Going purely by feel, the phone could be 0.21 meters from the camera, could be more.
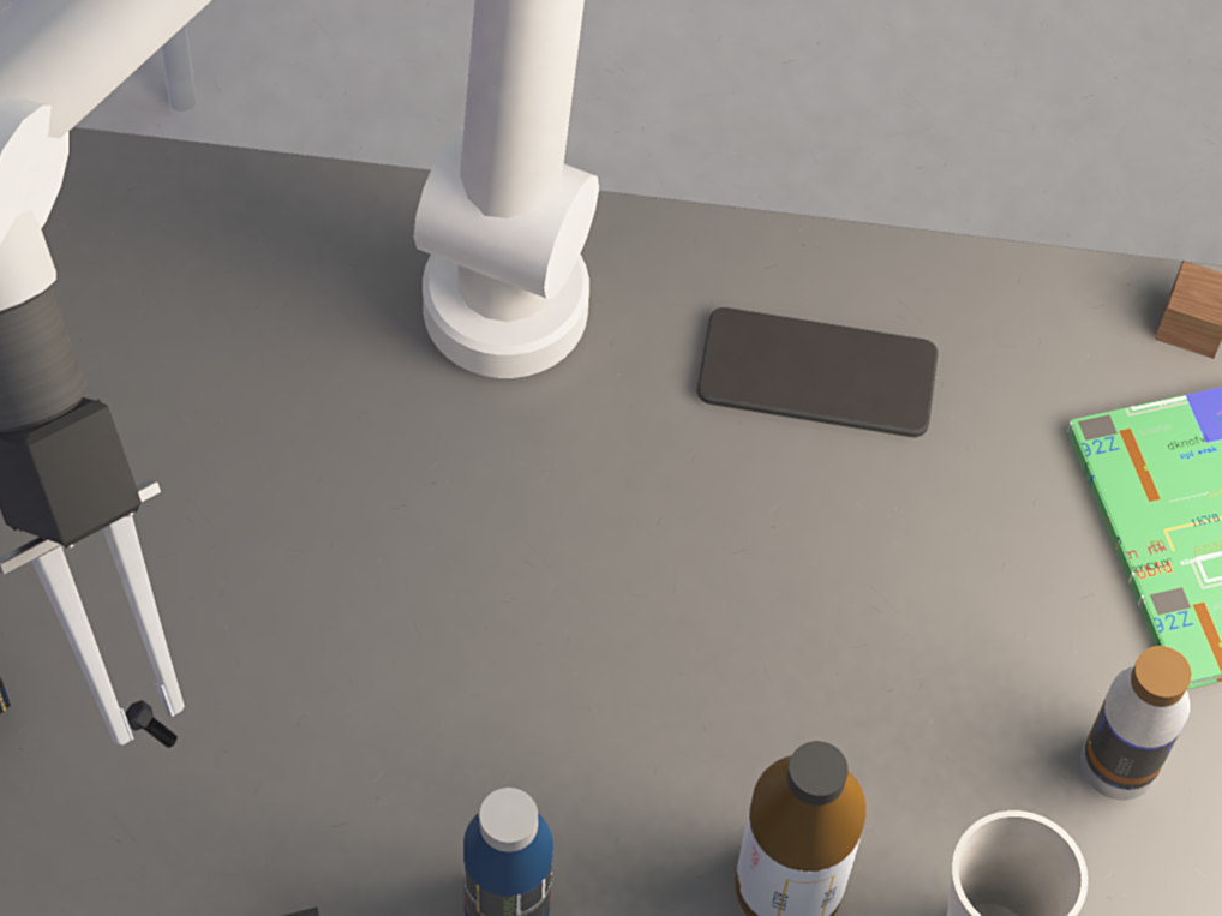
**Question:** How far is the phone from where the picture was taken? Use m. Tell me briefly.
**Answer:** About 1.72 meters from the camera.

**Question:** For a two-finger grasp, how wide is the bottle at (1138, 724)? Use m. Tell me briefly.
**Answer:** Probably around 0.04 meters.

